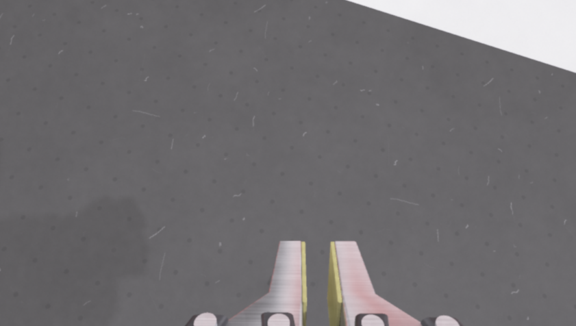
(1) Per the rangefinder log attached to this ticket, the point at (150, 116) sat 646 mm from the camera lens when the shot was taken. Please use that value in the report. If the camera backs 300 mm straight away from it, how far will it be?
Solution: 946 mm
